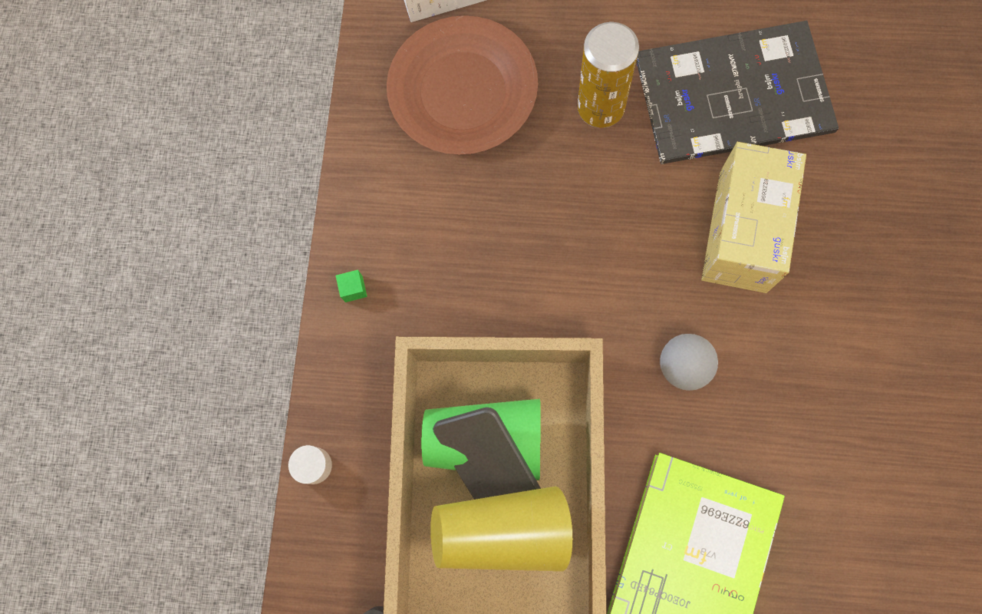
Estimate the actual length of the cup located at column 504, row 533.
123 millimetres
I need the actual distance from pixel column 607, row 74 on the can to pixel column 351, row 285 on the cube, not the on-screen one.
337 millimetres
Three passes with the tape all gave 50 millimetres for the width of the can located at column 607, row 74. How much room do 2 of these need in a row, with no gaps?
100 millimetres
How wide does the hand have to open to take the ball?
54 millimetres
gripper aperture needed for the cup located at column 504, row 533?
62 millimetres
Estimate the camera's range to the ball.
818 millimetres
